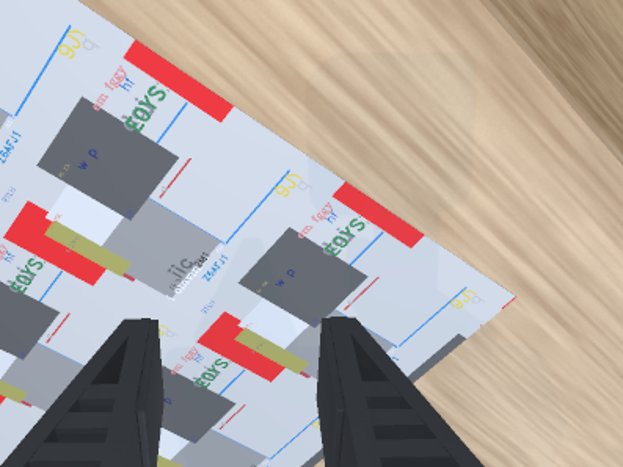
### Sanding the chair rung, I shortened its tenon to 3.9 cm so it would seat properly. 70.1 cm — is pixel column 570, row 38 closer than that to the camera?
no

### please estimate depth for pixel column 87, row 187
22.1 cm

